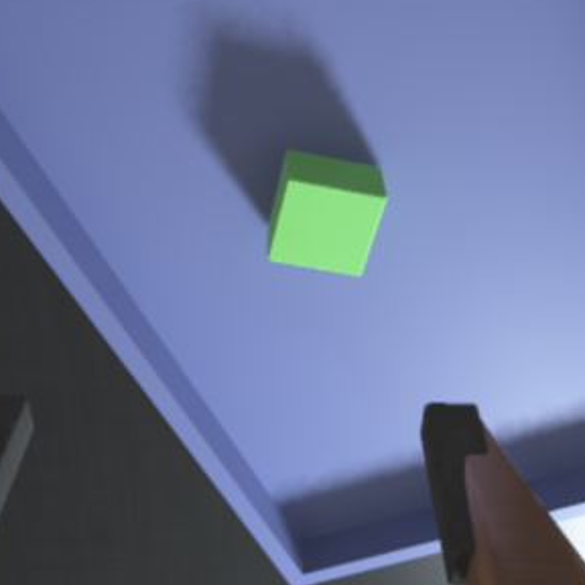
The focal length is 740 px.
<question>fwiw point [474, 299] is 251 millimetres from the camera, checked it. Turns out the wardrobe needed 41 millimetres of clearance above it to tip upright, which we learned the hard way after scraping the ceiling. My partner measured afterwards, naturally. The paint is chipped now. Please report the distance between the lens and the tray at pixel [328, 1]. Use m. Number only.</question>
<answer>0.188</answer>
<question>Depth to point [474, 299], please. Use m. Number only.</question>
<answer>0.251</answer>
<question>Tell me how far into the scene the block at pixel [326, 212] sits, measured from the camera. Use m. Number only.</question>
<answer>0.208</answer>
